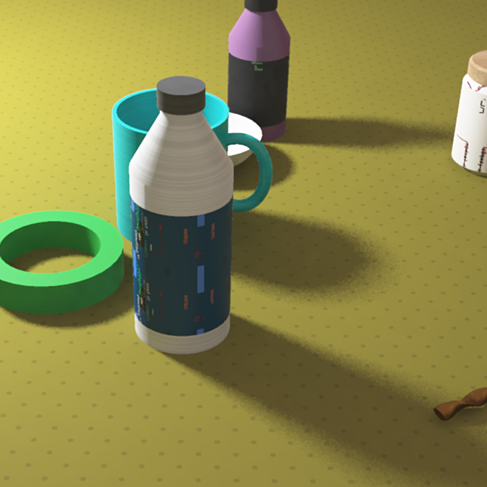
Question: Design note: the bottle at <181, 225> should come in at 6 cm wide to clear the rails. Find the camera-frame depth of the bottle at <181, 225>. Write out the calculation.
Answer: Physical span ≈ 6.5 cm
Opposite edges: (131, 215), (232, 215)
Span in pixels = 232 − 131 = 101 px
Focal length ≈ 1050 px
Distance from the camera = focal length × physical span ÷ span in pixels = 1050 × 6.5 ÷ 101 = 67.6 cm
